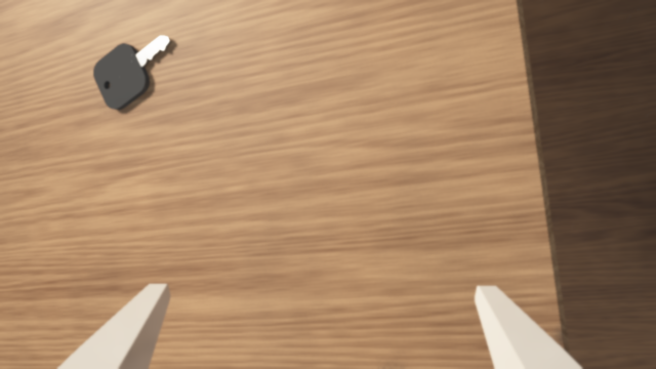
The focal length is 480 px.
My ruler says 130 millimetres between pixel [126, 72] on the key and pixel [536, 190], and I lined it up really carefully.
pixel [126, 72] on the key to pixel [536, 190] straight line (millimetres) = 130
